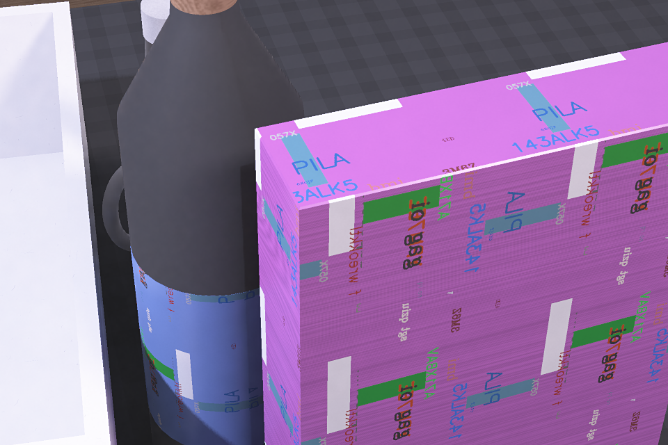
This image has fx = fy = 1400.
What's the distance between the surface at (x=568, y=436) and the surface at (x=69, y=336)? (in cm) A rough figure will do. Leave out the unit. 33
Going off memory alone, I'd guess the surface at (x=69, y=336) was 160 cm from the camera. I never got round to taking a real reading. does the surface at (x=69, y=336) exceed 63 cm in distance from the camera yep
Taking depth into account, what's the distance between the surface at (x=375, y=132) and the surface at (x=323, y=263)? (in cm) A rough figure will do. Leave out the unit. 6
